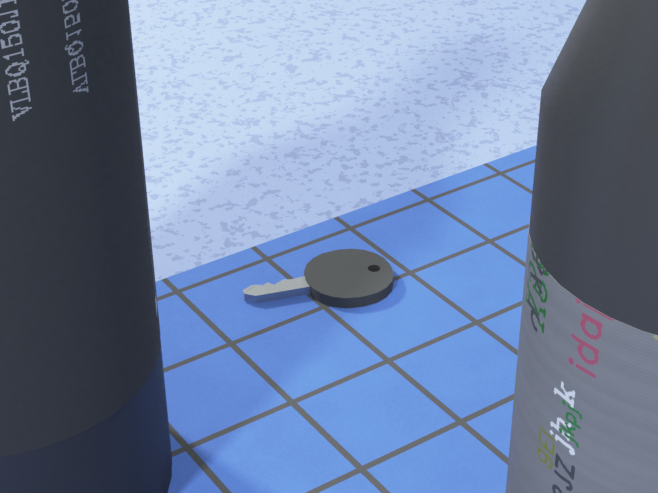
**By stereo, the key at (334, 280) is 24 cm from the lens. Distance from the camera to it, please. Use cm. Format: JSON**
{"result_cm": 24}

